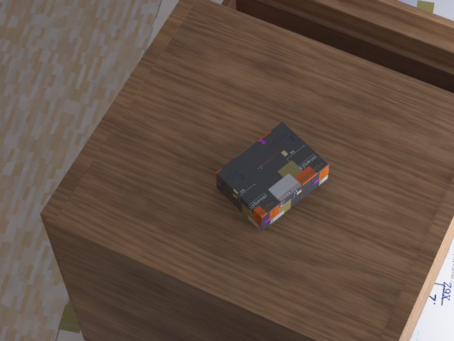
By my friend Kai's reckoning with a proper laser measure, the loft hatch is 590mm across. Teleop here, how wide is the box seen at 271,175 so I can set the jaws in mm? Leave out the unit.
95
